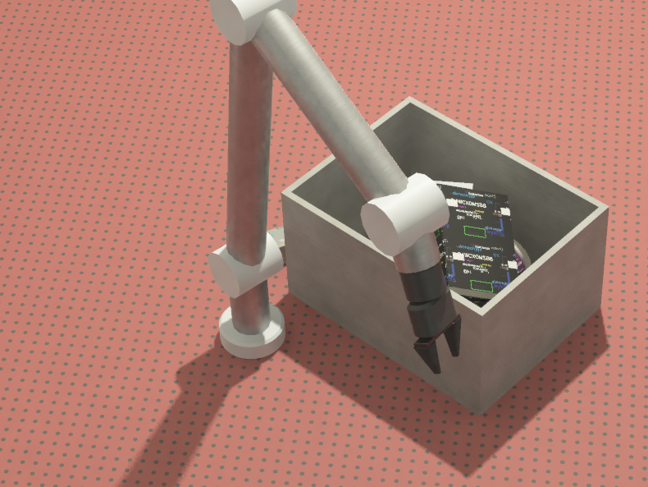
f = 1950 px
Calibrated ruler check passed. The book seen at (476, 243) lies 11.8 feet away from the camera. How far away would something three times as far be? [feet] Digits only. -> 35.4
